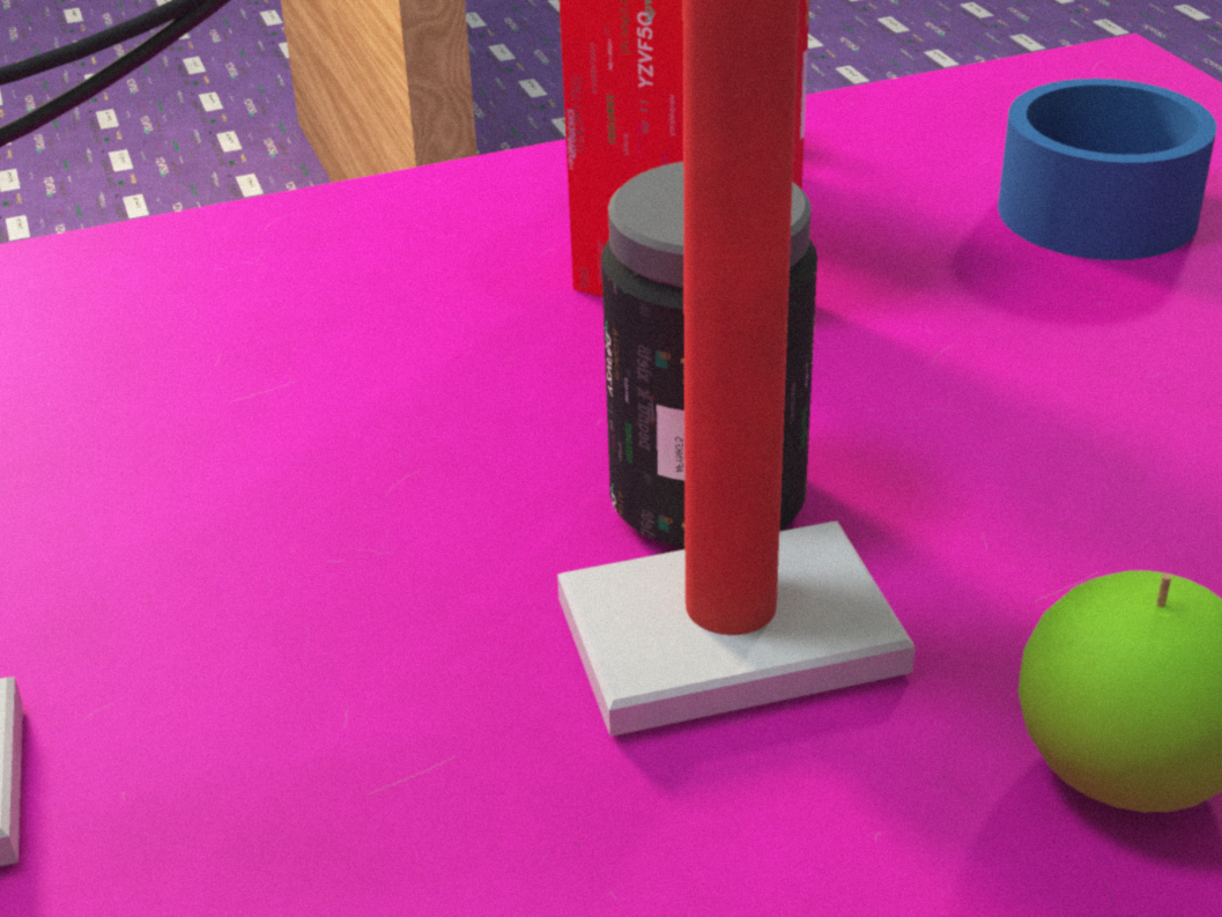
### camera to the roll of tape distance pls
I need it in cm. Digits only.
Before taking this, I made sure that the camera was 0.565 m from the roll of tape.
56.5

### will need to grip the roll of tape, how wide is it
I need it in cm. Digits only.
6.8

